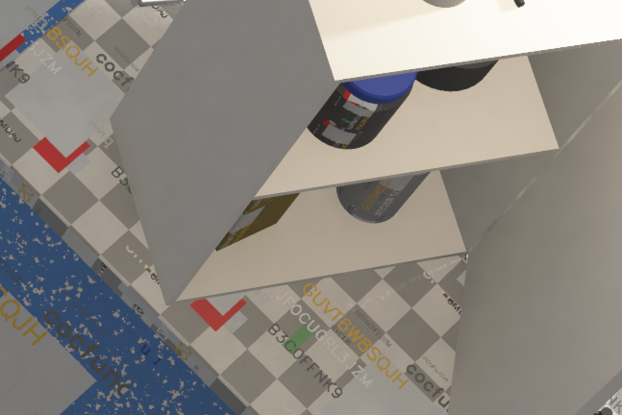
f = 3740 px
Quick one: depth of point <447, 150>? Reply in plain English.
3.38m from the camera.
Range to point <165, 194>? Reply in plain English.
Roughly 3.47m.
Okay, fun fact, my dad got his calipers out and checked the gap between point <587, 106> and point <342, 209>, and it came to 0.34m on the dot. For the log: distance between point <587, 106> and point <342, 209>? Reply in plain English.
From what you told me, 0.34m.
